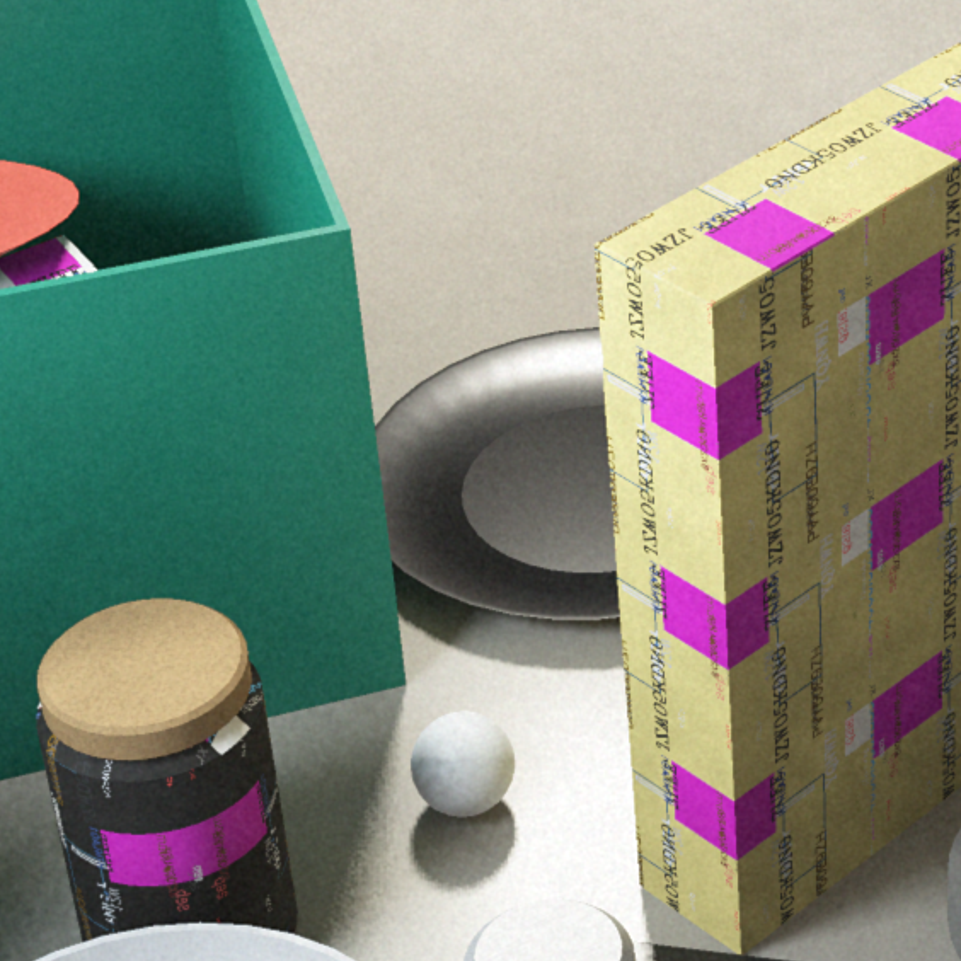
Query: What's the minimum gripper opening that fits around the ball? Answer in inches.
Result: Roughly 1.5 inches.
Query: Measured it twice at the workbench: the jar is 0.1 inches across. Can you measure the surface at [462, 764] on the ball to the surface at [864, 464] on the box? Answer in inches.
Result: Roughly 8.6 inches.
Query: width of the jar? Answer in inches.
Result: I think there's been a mix-up: it looks like 2.9 inches, not 0.1 inches.
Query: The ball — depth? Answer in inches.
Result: Roughly 46.4 inches.
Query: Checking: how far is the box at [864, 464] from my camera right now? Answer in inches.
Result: Roughly 42.4 inches.
